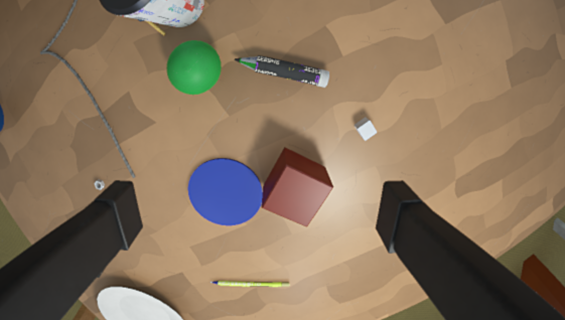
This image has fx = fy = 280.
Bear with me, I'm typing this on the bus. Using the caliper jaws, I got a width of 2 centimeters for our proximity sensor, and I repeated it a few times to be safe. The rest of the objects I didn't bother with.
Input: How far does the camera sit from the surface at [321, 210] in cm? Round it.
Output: 37 centimeters.
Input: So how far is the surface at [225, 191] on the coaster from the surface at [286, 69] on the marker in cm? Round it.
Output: 17 centimeters.
